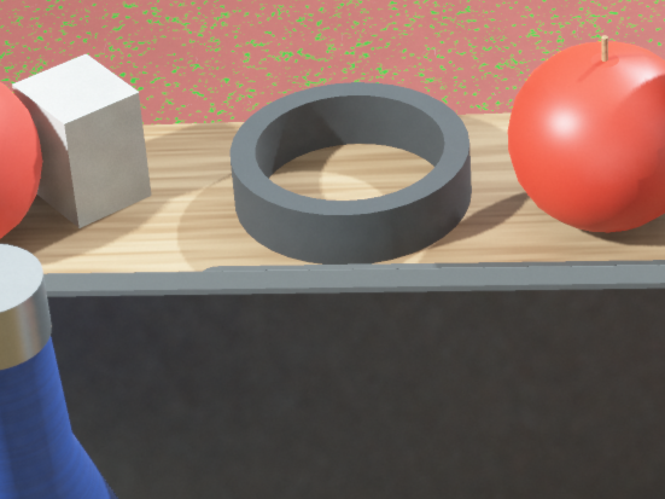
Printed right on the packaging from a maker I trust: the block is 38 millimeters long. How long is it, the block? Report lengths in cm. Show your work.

Real size = 3.8 cm (as stated)
There's nothing to calculate: the length is 3.8 cm.
